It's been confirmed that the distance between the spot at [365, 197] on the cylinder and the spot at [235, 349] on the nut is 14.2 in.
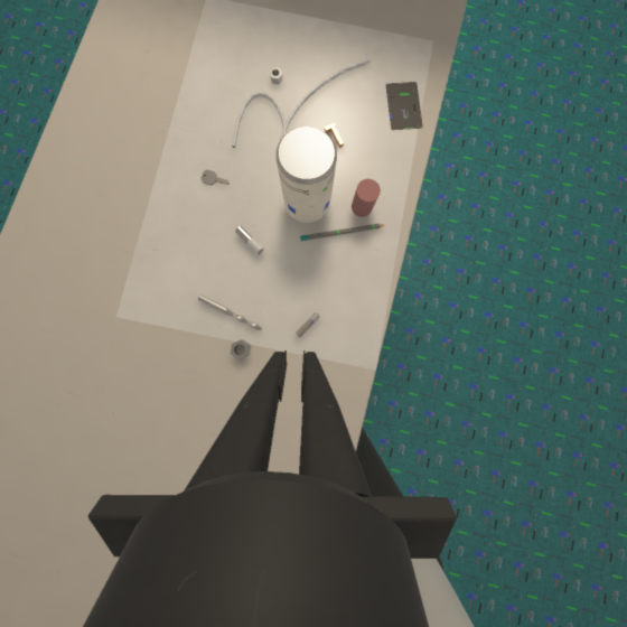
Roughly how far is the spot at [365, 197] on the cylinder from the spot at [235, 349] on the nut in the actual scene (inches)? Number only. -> 14.2
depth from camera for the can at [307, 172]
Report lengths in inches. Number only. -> 14.6
